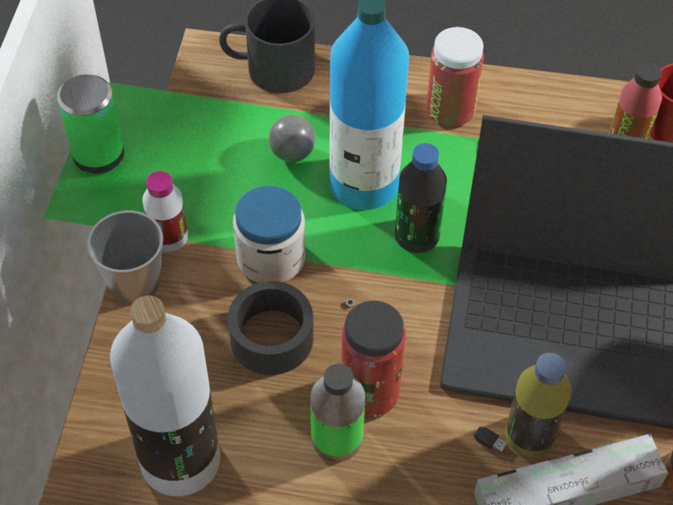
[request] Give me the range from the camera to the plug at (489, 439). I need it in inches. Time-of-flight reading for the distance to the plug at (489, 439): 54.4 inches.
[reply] 54.4 inches.
